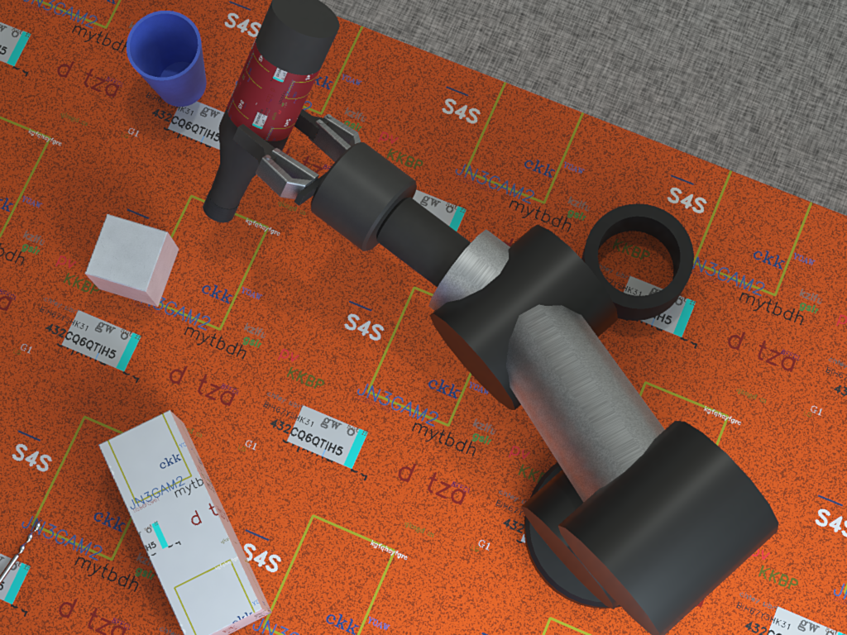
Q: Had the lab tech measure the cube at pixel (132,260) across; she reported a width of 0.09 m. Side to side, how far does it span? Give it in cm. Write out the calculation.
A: Physical span ≈ 9.0 cm (from the question)
Answer: 9.0 cm
